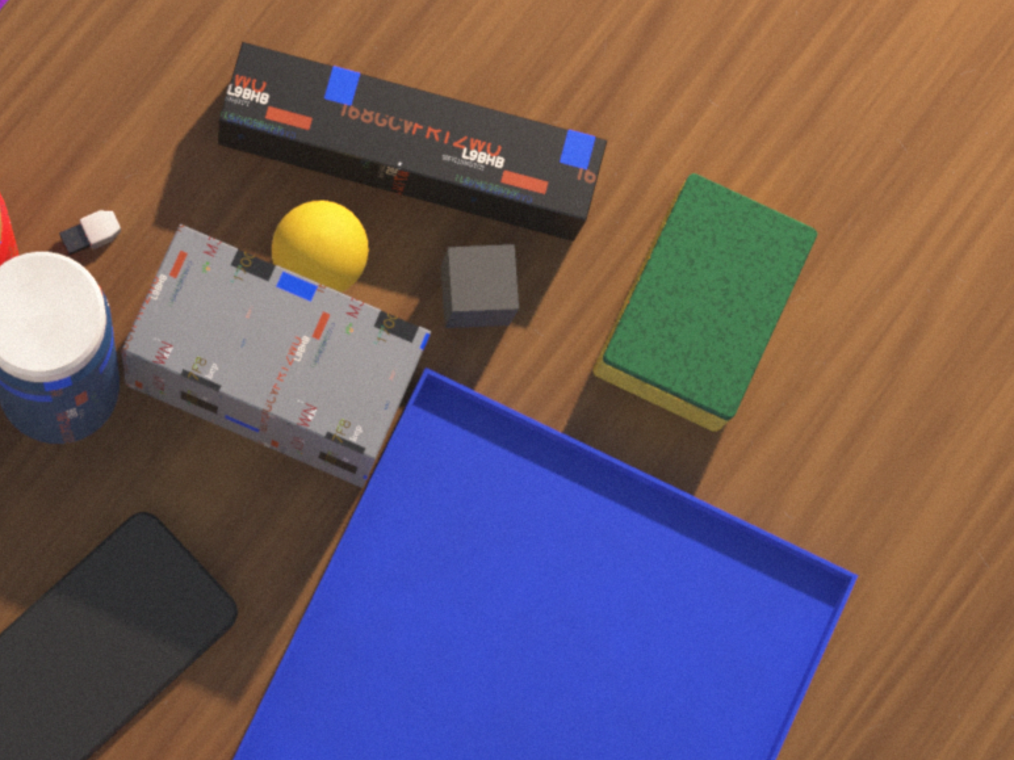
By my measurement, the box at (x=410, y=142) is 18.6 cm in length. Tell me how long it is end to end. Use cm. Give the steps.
Real size = 18.6 cm (given)
There's nothing to calculate: the length is 18.6 cm.
